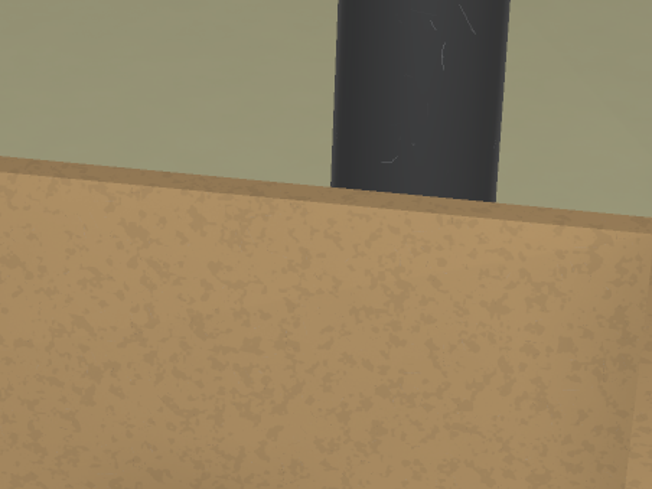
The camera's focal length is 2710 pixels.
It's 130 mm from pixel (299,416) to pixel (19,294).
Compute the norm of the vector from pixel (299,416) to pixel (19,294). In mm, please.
130
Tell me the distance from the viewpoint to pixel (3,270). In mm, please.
1147
